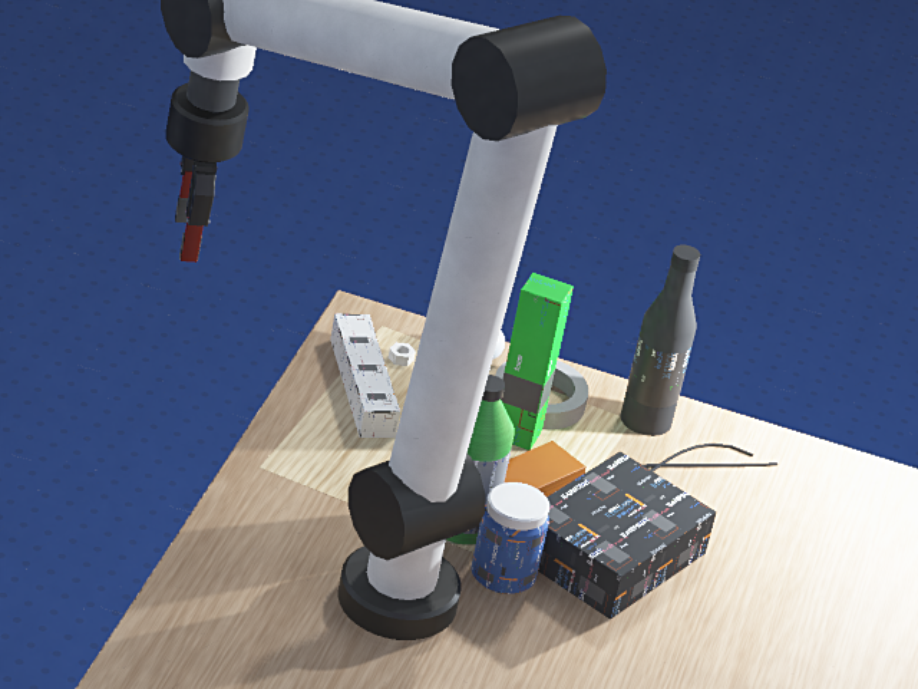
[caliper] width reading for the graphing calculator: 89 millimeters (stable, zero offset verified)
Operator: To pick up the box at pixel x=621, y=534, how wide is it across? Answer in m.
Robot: 0.15 m
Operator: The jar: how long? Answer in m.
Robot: 0.11 m
